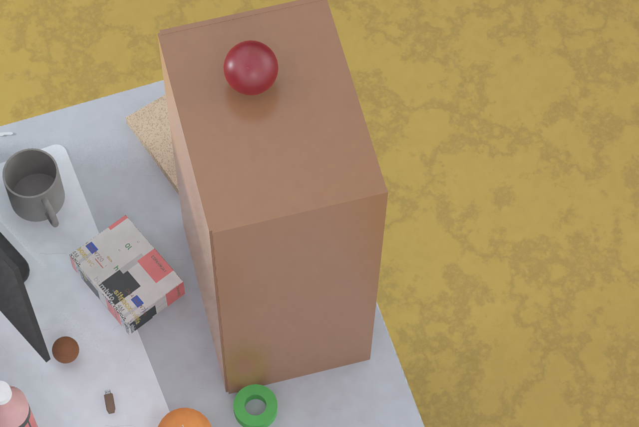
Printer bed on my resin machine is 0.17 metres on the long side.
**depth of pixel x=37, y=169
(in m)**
2.67 metres.

